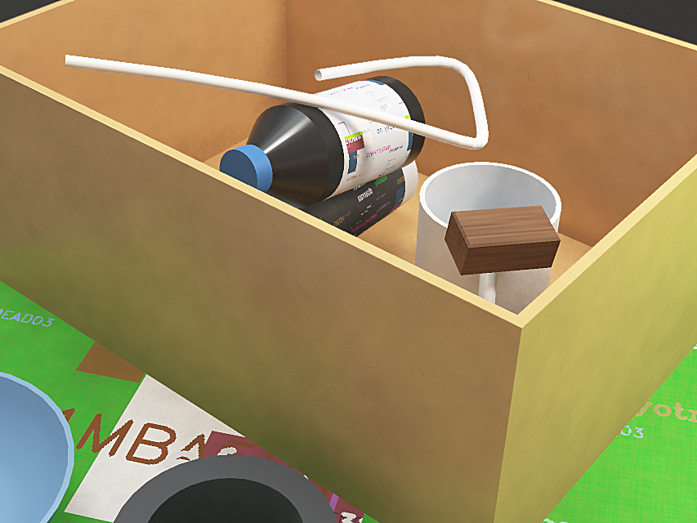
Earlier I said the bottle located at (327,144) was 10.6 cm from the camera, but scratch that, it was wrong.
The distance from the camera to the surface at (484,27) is 76.3 cm.
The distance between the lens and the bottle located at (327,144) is 65.2 cm.
